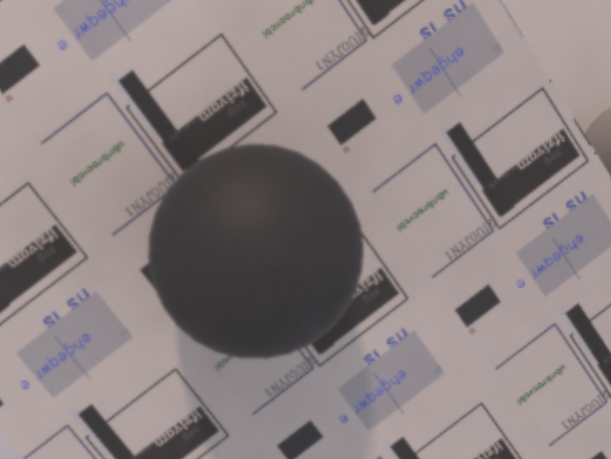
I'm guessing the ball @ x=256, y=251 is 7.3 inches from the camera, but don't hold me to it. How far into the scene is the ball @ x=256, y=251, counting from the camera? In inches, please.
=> 4.3
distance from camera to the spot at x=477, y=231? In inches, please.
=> 6.4
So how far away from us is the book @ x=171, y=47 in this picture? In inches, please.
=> 5.7
